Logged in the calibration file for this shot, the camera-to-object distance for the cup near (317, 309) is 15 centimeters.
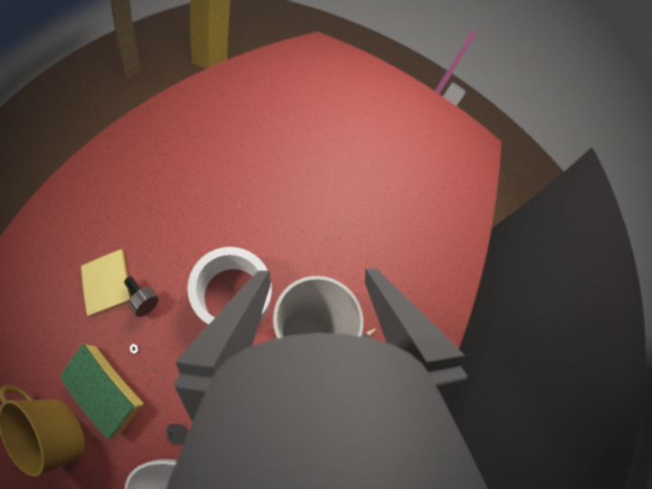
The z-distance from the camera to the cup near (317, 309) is 15 centimeters.
